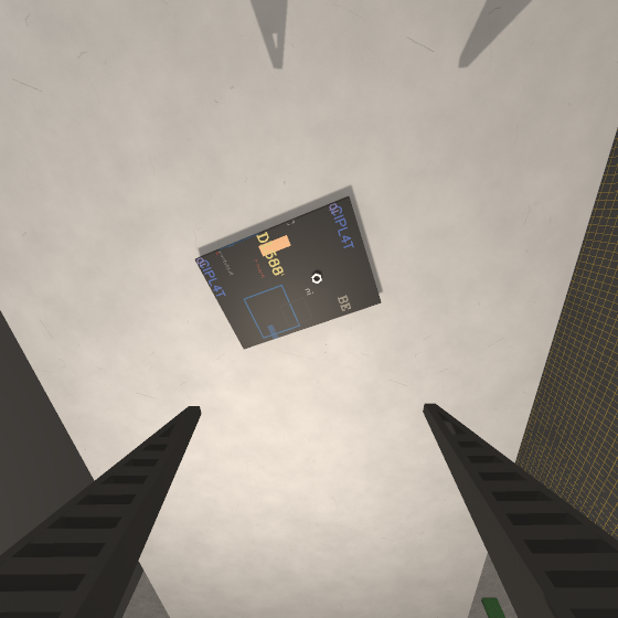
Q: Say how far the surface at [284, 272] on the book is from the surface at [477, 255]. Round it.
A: 21 centimetres
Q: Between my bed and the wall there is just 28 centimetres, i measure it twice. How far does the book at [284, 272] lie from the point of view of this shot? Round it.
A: 29 centimetres
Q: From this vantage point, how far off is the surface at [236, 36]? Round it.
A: 23 centimetres
